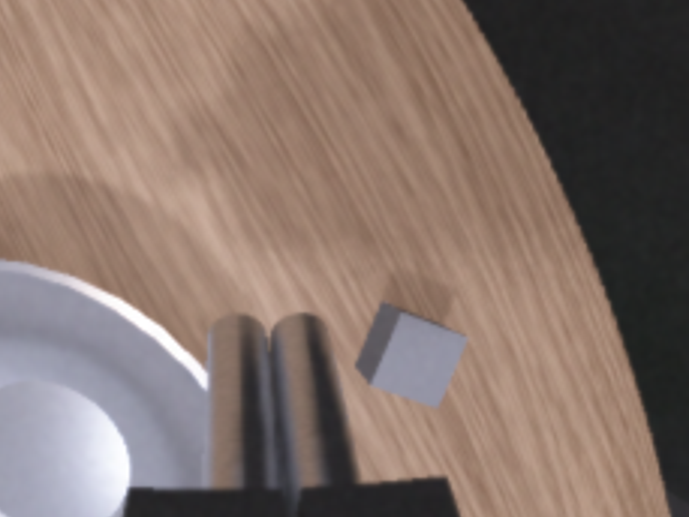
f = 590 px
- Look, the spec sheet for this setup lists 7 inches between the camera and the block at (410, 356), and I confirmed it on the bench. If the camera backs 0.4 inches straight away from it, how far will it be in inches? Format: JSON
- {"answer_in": 7.4}
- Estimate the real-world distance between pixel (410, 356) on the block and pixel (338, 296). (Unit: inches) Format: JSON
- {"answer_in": 1.3}
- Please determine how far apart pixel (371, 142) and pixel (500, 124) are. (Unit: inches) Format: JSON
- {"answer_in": 2}
